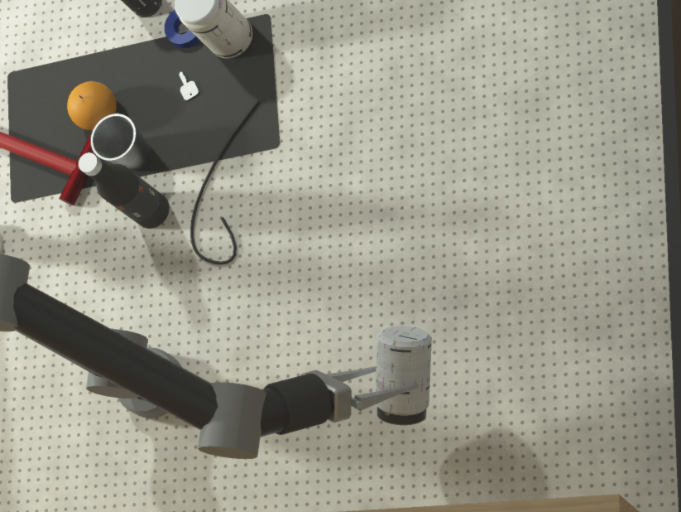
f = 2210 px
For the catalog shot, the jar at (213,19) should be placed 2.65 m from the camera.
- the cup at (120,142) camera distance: 3.51 m
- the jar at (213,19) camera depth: 3.38 m
